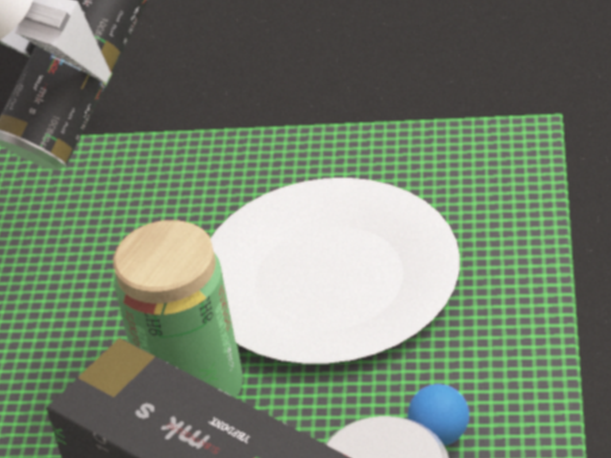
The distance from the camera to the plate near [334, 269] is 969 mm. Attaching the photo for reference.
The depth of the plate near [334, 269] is 969 mm.
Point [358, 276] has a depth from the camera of 963 mm.
